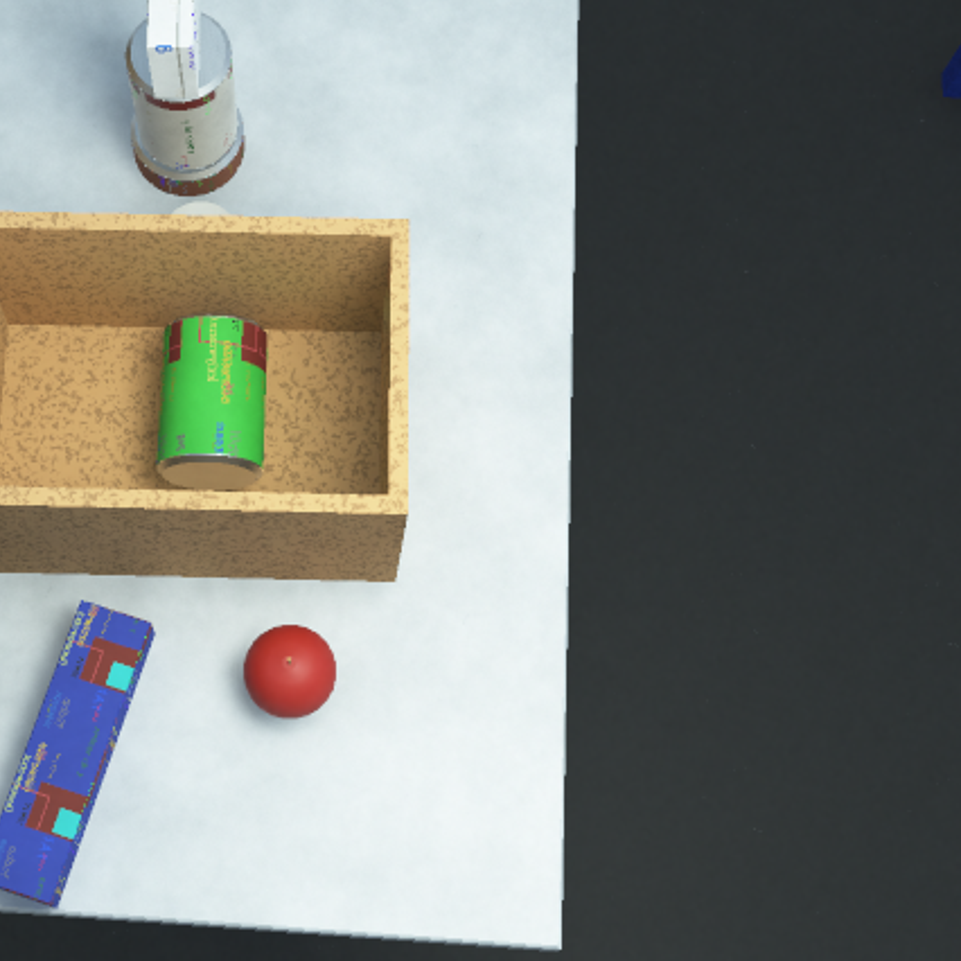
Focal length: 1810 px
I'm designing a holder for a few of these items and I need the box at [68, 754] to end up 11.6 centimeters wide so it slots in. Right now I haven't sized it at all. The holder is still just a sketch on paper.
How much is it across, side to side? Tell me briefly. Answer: Somewhere near 5.5 centimeters.
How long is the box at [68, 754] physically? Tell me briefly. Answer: I'd say 19.5 centimeters.
